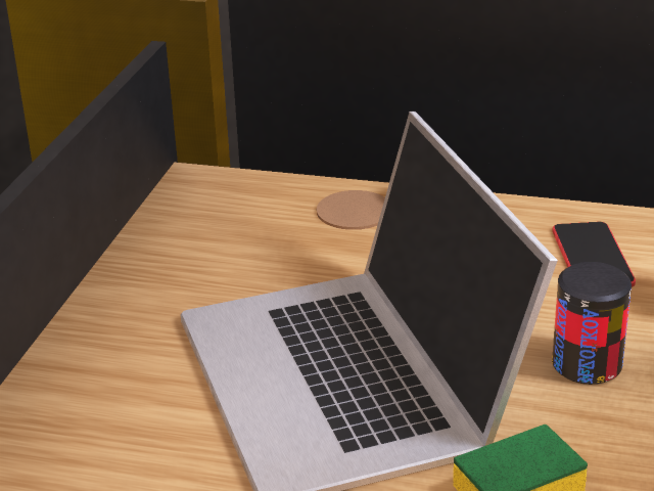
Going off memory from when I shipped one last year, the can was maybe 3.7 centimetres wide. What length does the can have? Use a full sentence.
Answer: The span of the can along its longest direction is 12.5 centimetres.
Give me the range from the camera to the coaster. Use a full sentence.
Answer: The camera sees the coaster at a depth of 166.4 centimetres.
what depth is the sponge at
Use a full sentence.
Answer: The sponge is at a depth of 118 centimetres.
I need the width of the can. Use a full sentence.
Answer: For the can, the width is 7.2 centimetres.
